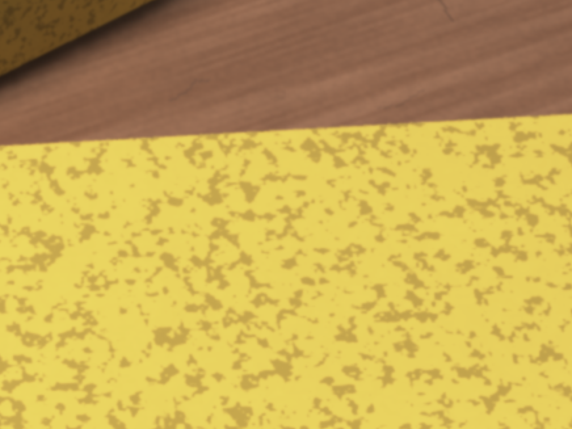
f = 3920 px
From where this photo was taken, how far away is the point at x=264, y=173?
14.6 inches
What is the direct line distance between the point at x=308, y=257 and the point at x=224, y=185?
0.5 inches
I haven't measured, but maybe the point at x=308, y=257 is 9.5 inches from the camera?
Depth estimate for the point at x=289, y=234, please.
14.4 inches
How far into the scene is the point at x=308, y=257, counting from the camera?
14.3 inches
